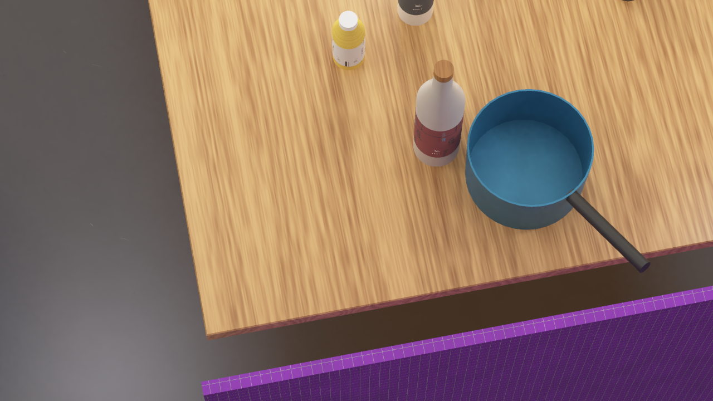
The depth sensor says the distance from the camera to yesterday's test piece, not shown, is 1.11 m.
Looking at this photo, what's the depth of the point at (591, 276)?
3.71 m.

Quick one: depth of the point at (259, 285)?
3.05 m.

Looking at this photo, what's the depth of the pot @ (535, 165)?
3.11 m.

